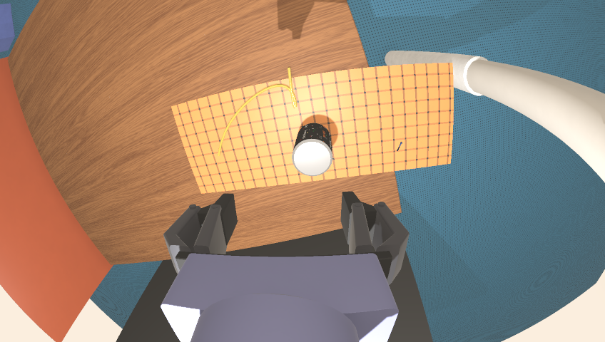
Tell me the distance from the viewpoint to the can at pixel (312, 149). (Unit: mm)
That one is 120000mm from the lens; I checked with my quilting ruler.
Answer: About 442mm, going by the photo. Is 120000mm a typo?
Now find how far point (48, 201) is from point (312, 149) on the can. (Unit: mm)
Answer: 1097mm
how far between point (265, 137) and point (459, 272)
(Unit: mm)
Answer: 2065mm
